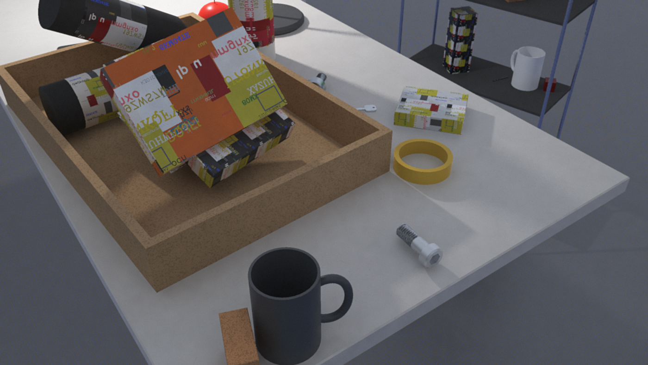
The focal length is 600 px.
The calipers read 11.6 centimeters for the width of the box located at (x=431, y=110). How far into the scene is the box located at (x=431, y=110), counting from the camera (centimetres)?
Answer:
103.8
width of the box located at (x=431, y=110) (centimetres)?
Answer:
11.6
